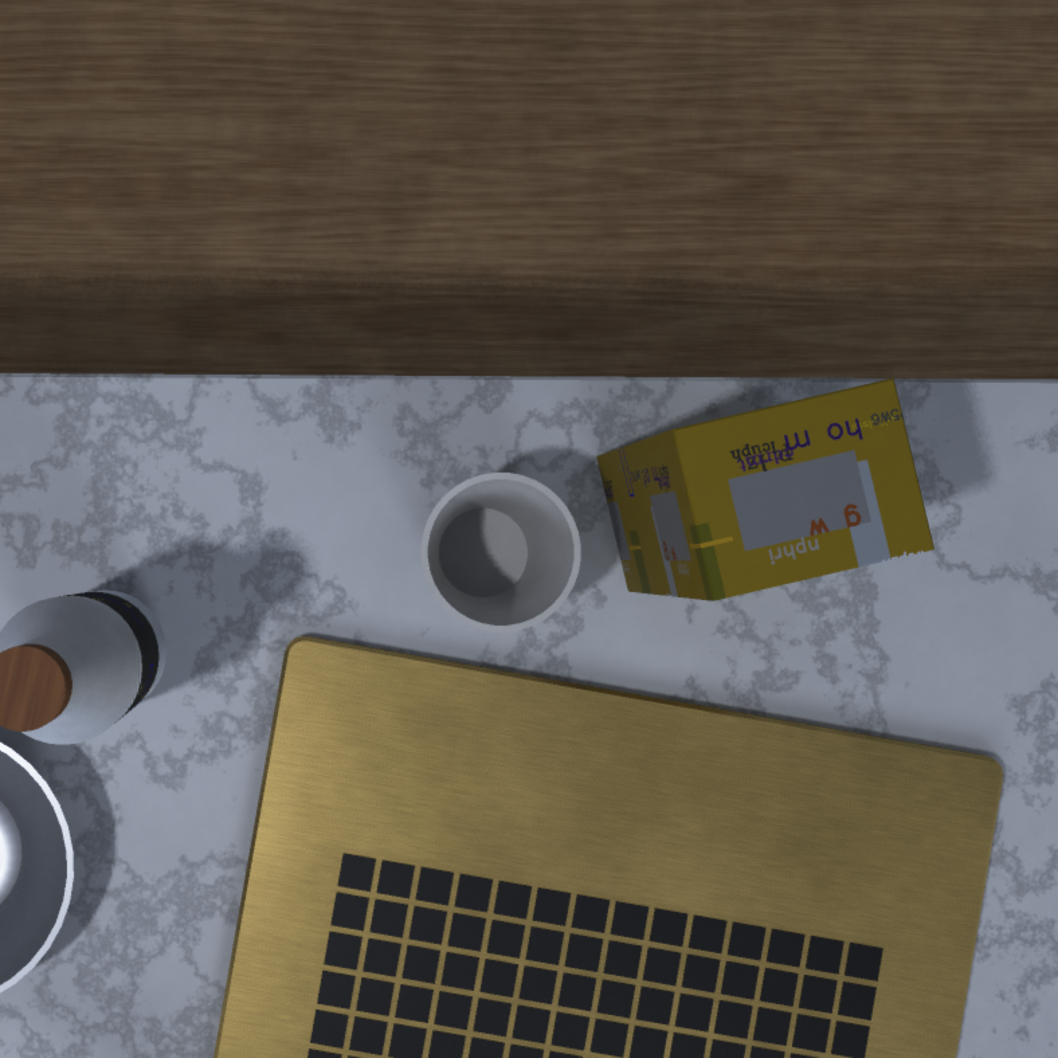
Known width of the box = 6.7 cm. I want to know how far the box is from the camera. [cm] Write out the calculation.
True span ≈ 6.7 cm (from the question)
Edges: (744, 412), (784, 583)
Apparent span = √((784 - 744)² + (583 - 412)²) = 176 px
Focal length ≈ 1680 px
Distance = focal length · true span / apparent span = 1680 · 6.7 / 176 = 64.0 cm
